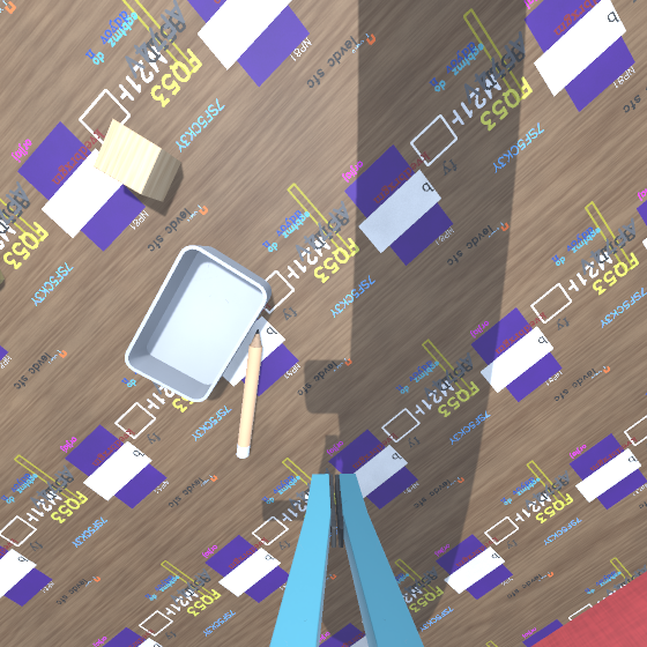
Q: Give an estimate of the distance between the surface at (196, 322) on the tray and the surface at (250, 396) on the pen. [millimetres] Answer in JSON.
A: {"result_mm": 69}
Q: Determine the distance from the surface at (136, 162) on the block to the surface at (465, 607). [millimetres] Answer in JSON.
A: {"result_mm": 478}
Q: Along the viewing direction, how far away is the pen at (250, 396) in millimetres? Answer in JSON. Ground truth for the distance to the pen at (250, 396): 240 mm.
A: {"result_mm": 240}
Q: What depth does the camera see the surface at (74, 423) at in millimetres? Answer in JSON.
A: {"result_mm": 249}
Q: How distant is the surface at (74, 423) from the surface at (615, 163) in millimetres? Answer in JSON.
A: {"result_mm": 458}
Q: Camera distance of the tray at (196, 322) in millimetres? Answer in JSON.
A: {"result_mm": 232}
